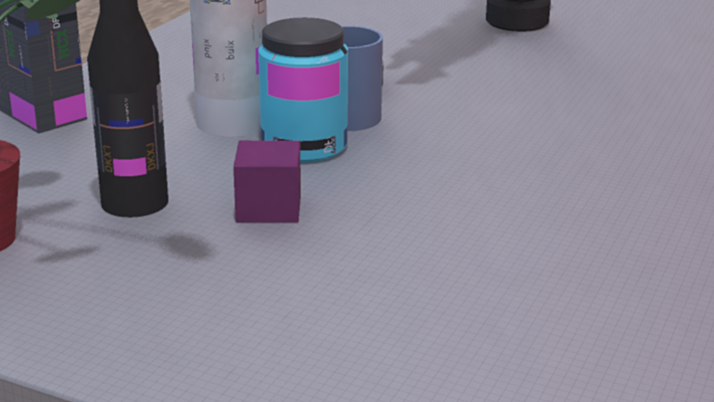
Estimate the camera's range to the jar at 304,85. 1070 mm.
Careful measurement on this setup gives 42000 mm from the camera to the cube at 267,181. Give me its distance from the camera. 42000 mm can't be right. It looks like about 979 mm.
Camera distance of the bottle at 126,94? 954 mm.
